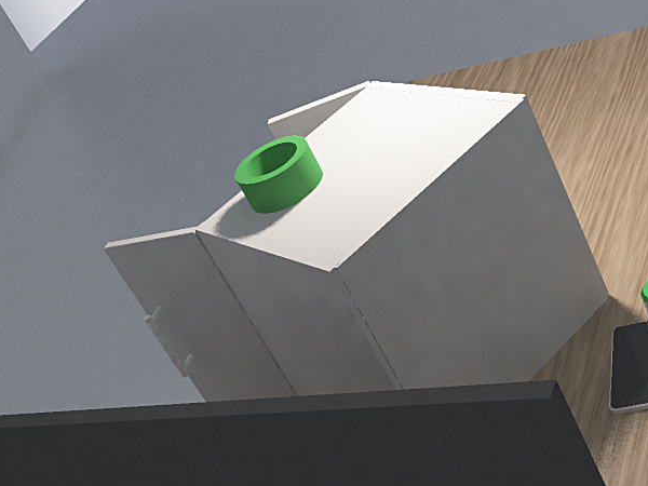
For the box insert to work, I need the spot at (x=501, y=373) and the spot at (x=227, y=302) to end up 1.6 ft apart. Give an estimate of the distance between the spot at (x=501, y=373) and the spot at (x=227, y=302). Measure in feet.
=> Close to 1.3 ft.
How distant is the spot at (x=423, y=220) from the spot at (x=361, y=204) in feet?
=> I'd say 0.3 ft.
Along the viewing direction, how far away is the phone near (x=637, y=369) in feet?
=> Somewhere near 4.8 ft.
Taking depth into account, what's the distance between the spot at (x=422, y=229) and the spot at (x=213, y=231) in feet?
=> Looks like 1 ft.
